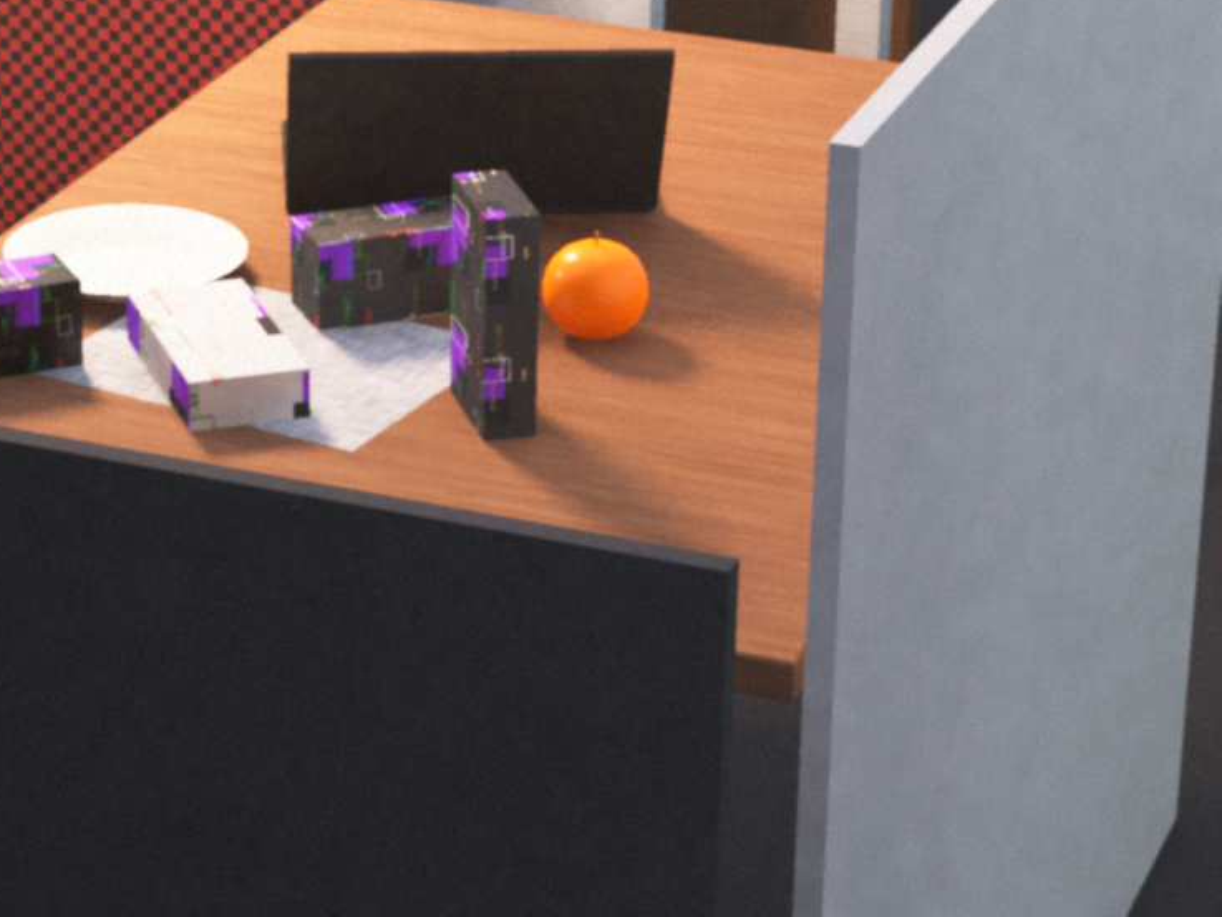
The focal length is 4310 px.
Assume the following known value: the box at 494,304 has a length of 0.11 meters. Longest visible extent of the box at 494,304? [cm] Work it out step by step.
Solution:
Physical span ≈ 11.0 cm, as given
Answer: 11.0 cm
